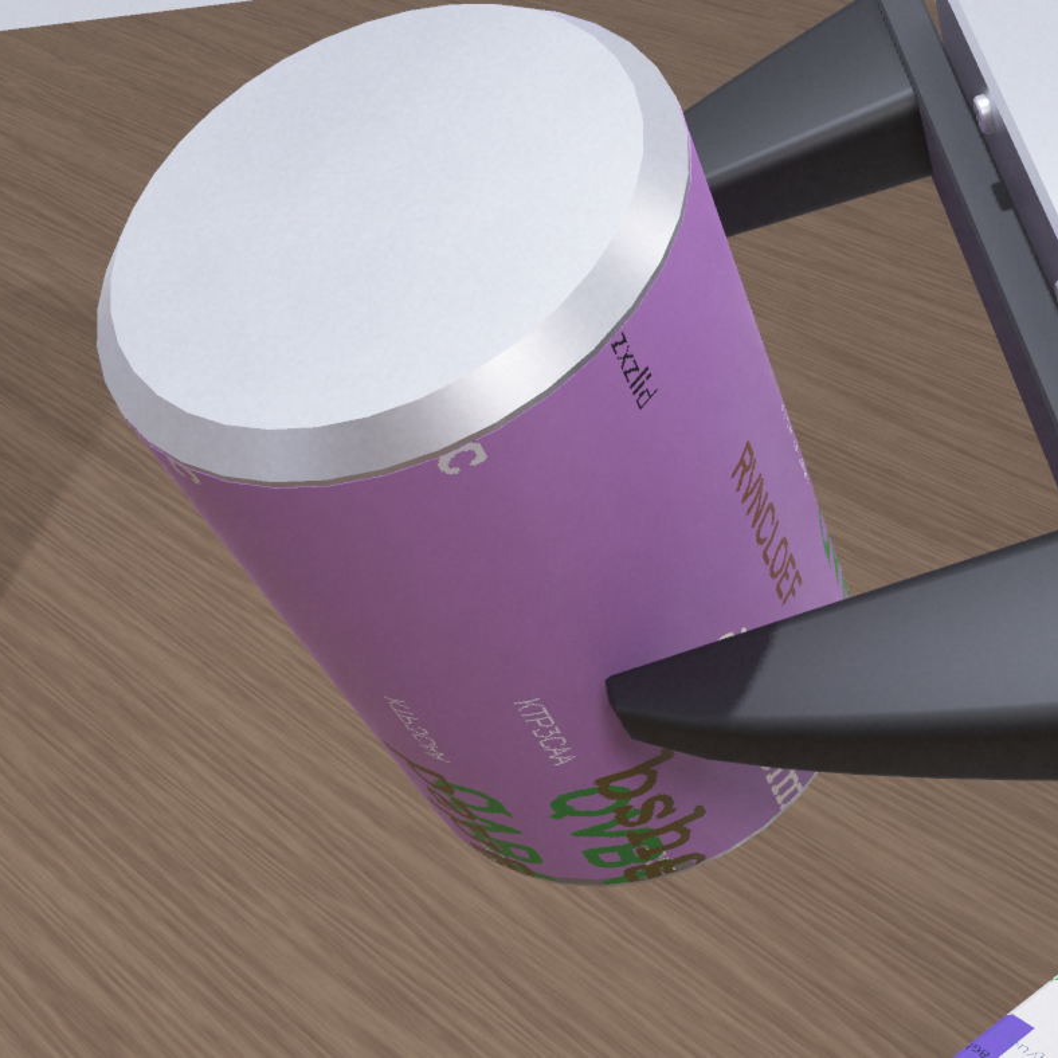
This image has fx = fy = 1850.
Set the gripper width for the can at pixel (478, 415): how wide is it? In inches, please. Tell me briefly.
2.7 in, roughly.
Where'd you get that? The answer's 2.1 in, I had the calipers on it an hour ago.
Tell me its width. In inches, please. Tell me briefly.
The stated value is 2.1 in.
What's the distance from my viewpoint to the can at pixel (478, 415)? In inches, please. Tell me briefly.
That's 5.8 in.
